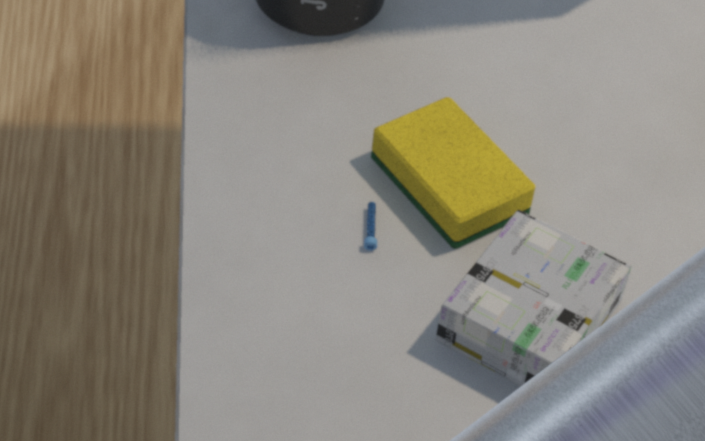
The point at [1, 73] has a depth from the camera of 206.2 cm.
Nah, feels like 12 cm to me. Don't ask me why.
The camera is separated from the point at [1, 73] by 206.2 cm.
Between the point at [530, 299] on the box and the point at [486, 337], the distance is 3.3 cm.
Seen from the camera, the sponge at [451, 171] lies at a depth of 99.1 cm.
